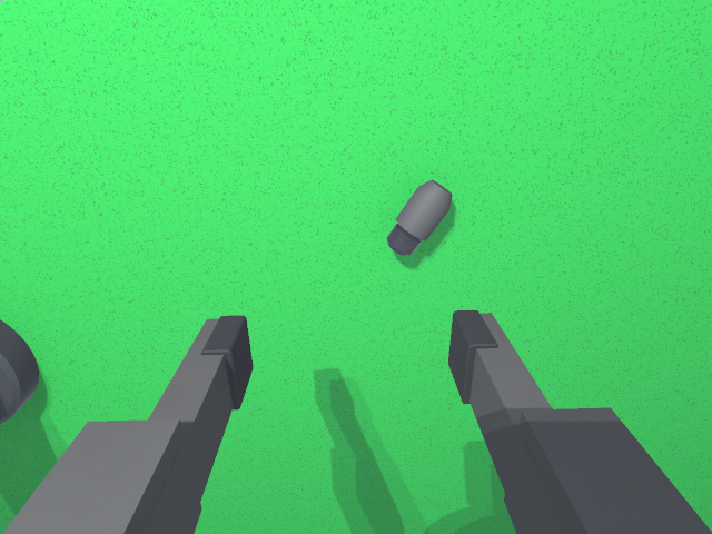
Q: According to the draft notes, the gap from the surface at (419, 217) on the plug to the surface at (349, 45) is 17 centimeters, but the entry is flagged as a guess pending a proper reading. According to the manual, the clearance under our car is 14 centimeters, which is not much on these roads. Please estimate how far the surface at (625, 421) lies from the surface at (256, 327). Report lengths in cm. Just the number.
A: 27.1
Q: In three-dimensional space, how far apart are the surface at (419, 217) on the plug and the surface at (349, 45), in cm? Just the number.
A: 8.9
